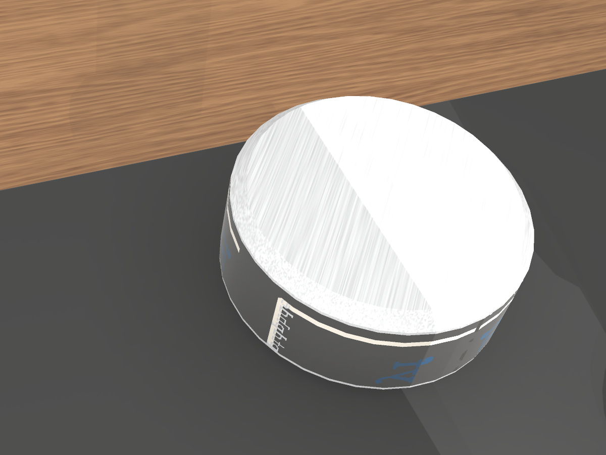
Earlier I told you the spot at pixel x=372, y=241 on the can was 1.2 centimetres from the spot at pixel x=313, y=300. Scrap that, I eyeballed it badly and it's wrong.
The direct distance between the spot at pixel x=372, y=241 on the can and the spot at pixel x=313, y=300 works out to 2.4 centimetres.
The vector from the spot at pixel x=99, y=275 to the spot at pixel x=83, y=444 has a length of 5.2 centimetres.
